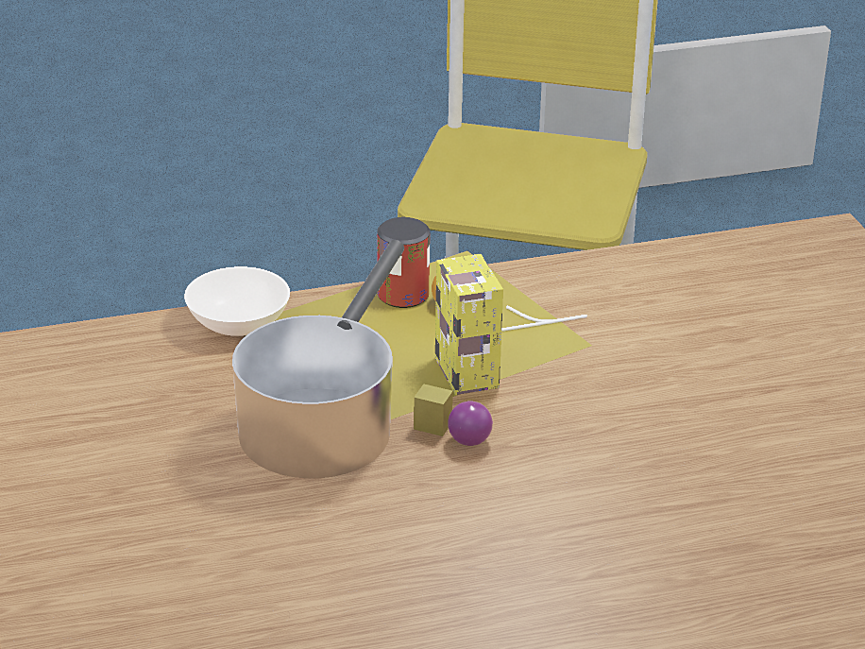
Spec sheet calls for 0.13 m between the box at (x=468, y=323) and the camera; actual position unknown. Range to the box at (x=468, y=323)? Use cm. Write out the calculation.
Real size ≈ 17.9 cm
Edges: (469, 256), (469, 392)
Apparent size = 392 - 256 = 136 px
Focal length ≈ 1900 px
Depth = focal length * real size / apparent size = 1900 * 17.9 / 136 = 250.1 cm
